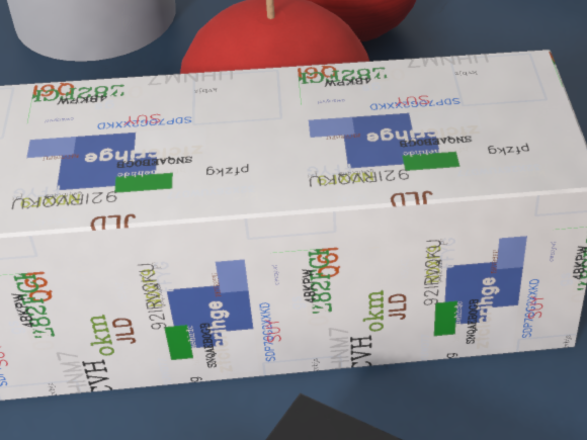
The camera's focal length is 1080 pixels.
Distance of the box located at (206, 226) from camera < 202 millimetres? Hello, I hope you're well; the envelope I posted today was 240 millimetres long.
No

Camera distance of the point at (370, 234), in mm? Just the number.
297

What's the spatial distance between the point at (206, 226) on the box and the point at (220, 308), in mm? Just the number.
33

